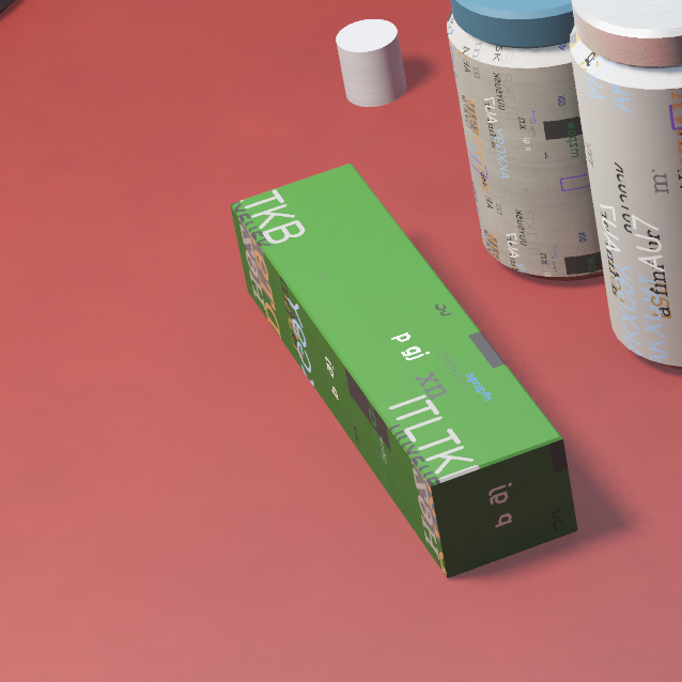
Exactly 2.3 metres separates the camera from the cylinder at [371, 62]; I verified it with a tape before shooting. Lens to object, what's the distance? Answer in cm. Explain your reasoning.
Depth = 230.0 cm (your figure)
No estimate is needed, so the answer is 230.0 cm.
